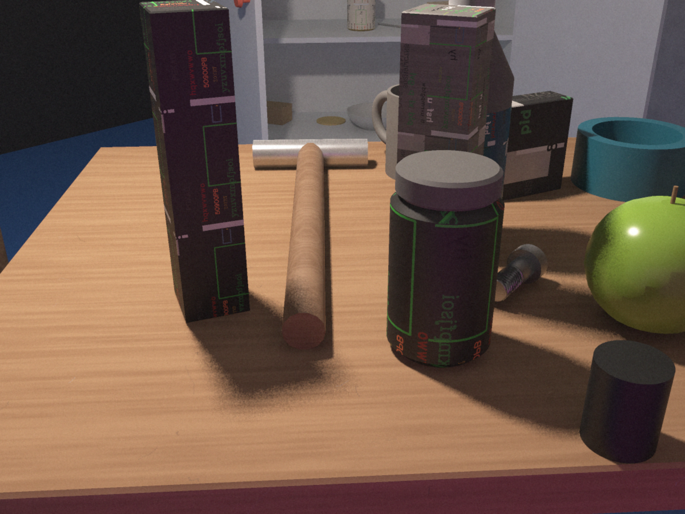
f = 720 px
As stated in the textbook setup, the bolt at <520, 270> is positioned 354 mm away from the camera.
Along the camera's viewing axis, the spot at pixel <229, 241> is 327 mm out.
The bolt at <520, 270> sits 354 mm from the camera.
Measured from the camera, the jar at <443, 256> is 276 mm away.
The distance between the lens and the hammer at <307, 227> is 389 mm.
